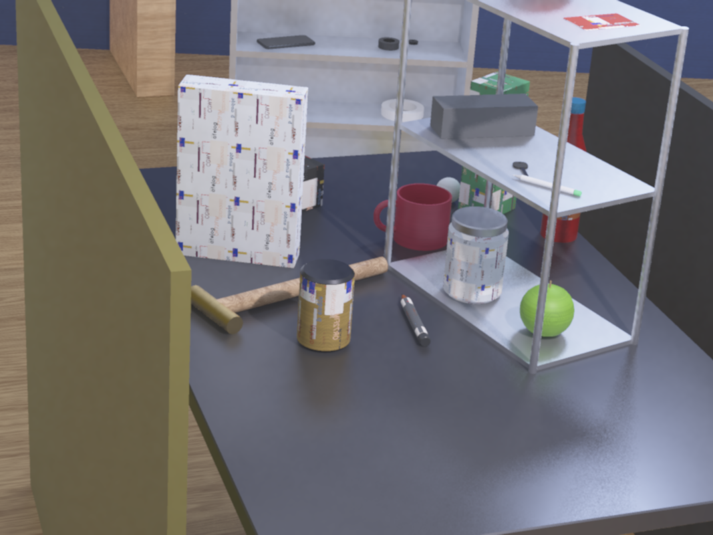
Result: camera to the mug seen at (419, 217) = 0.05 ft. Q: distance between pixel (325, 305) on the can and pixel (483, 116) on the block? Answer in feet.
My estimate is 1.2 ft.
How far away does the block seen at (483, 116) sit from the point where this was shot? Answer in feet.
That's 7.4 ft.
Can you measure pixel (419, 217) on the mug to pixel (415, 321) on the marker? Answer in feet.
Looks like 0.9 ft.
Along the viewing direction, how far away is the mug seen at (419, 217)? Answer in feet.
It looks closer to 8 ft, so I'd double-check that 0.05 ft.
